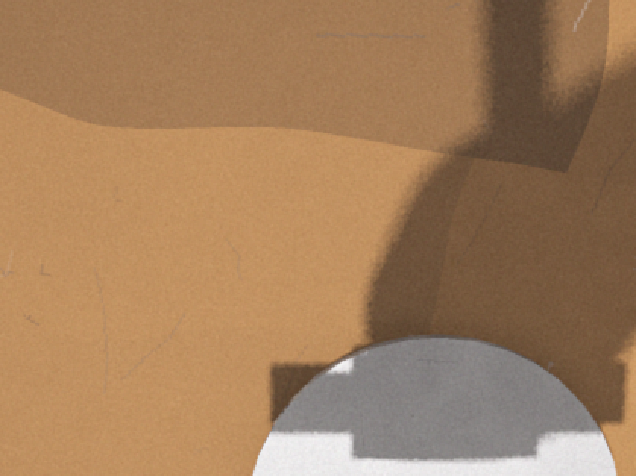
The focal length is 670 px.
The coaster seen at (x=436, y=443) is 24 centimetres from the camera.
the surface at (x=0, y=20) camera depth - 23.9 centimetres.
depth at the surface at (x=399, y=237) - 23.9 centimetres.
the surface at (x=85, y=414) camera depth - 25.1 centimetres.
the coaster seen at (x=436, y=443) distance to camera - 24 centimetres.
